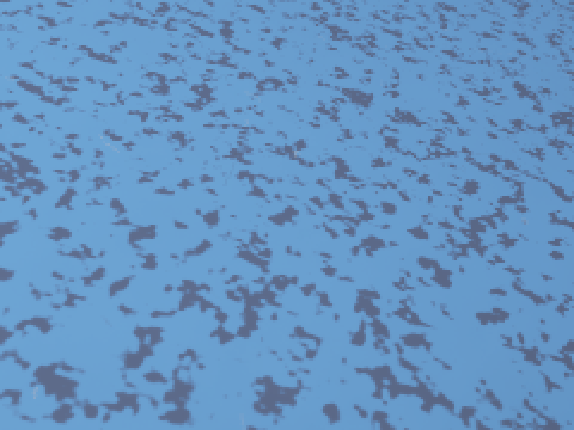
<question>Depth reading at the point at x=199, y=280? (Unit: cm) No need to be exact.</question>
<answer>20 cm</answer>
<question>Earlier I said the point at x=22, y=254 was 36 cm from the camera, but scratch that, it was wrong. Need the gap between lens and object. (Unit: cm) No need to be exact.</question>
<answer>20 cm</answer>
